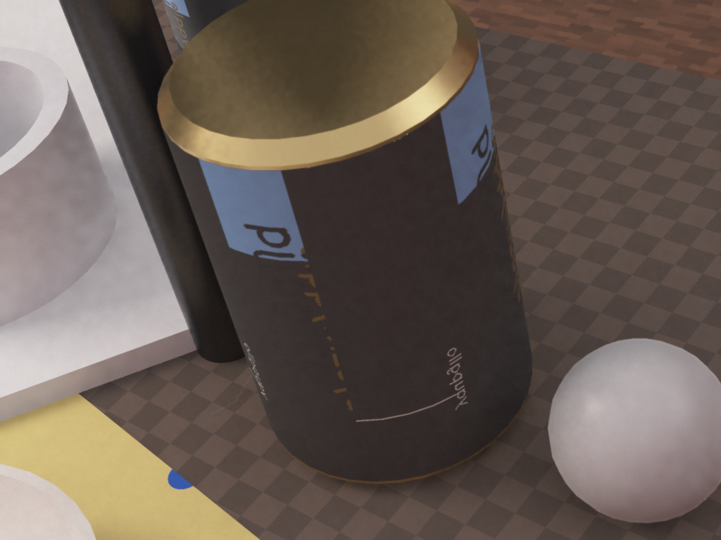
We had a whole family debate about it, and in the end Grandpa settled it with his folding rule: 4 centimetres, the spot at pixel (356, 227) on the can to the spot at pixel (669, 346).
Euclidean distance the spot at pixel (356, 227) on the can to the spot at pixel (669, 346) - 4 centimetres.
